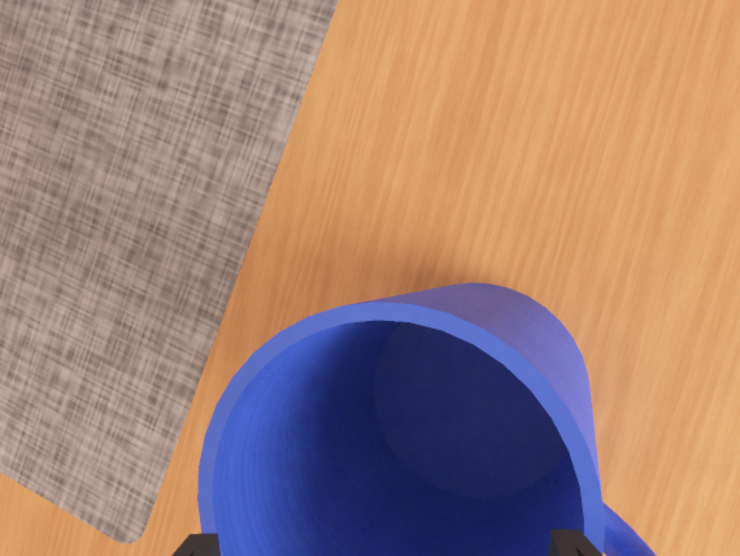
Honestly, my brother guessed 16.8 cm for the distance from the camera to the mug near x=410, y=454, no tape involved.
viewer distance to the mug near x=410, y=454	23 cm
